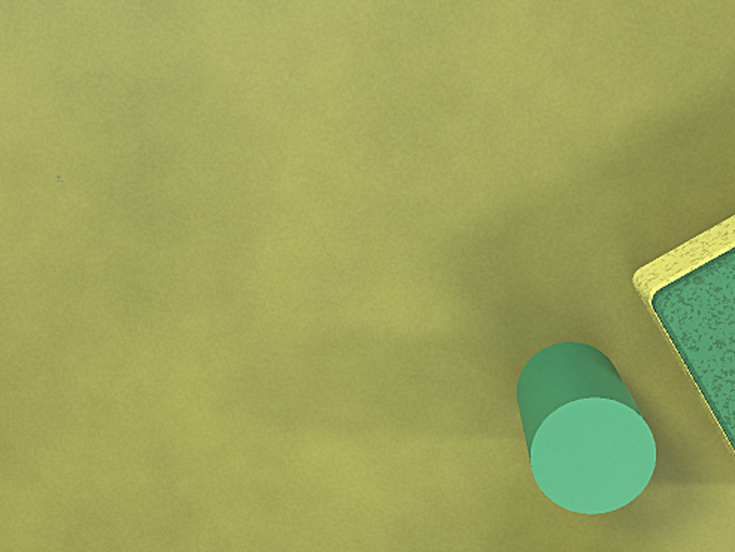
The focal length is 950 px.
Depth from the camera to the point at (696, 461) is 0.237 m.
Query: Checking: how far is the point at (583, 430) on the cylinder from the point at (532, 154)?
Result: 0.068 m
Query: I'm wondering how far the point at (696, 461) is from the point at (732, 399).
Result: 0.039 m
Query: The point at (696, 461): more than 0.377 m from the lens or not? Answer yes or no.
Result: no
